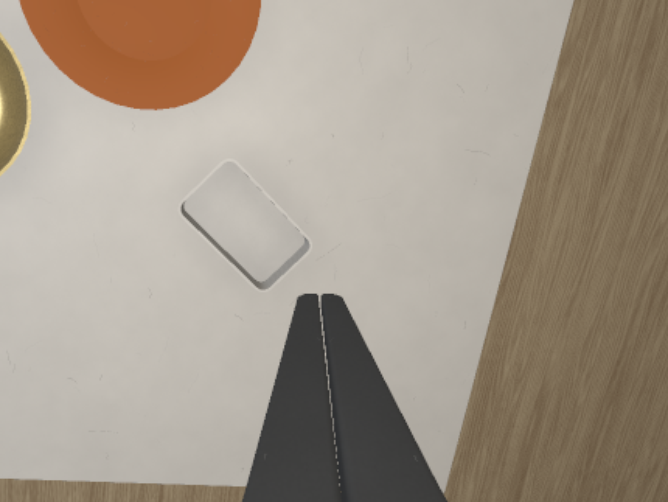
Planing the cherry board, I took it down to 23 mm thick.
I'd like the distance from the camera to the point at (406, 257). 477 mm
